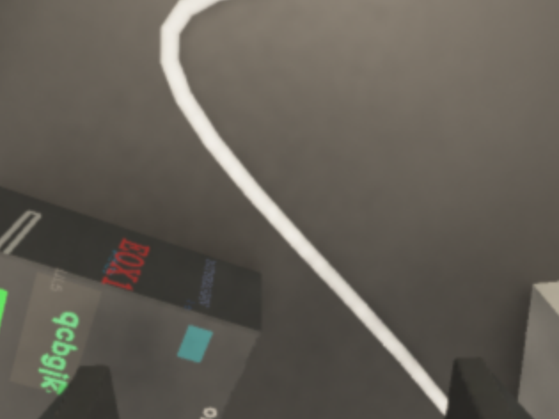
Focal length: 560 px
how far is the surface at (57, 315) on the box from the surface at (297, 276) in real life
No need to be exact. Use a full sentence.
Going straight from the surface at (57, 315) on the box to the surface at (297, 276) covers 7 cm.
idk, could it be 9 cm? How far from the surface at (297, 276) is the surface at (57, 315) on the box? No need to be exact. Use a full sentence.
The straight-line distance between the surface at (57, 315) on the box and the surface at (297, 276) is 7 cm.
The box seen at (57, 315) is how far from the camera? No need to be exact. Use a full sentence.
Along the camera's viewing axis, the box seen at (57, 315) is 14 cm out.
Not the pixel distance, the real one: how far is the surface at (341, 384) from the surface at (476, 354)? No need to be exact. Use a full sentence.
The segment joining the surface at (341, 384) and the surface at (476, 354) has a length of 5 cm.
